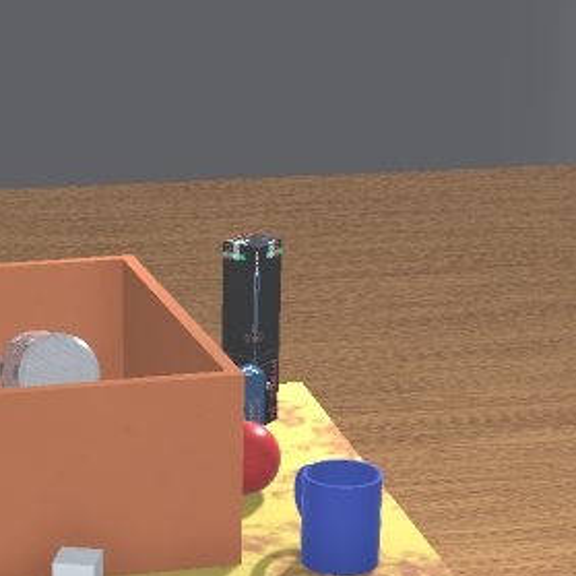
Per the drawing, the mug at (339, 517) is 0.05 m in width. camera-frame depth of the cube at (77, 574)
Approx. 1.19 m
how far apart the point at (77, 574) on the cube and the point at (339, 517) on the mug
Approx. 0.17 m
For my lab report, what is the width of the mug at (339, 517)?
0.05 m
